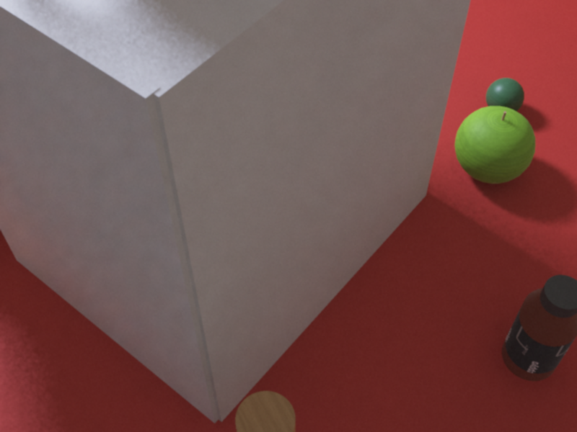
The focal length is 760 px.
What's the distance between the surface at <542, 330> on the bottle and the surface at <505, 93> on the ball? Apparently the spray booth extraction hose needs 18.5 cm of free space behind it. 30.3 cm
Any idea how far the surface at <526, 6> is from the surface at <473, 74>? 14.6 cm
